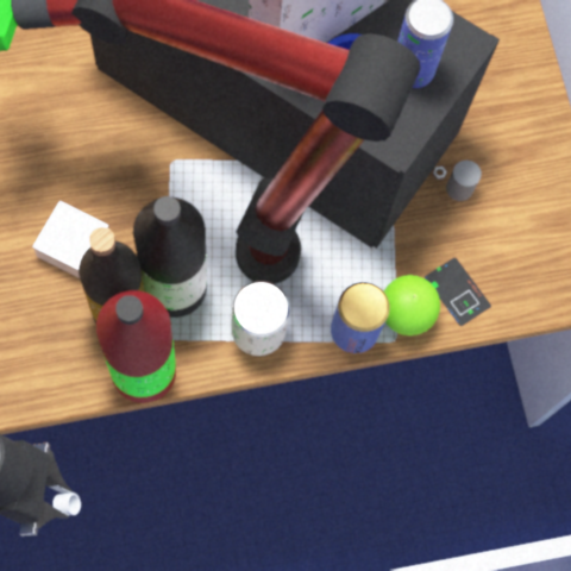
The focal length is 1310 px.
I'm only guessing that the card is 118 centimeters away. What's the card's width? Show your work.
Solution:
Distance ≈ 180.5 cm
Edge pixels: (442, 302), (473, 280)
Apparent size = √((473 - 442)² + (302 - 280)²) = 38 px
Actual size = distance · apparent size / focal length = 180.5 · 38 / 1310 = 5.2 cm
